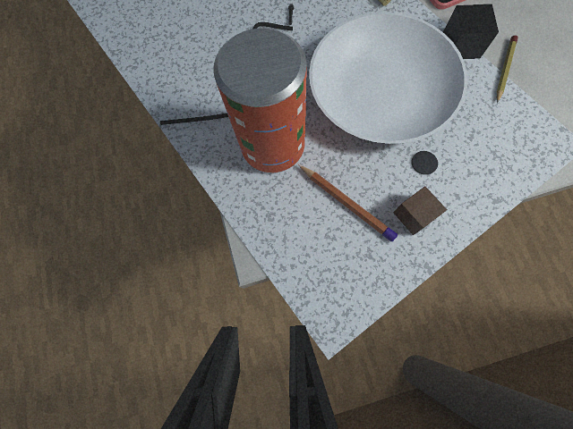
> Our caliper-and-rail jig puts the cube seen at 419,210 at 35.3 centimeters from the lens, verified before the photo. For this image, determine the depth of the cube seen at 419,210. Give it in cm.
35.3 centimeters
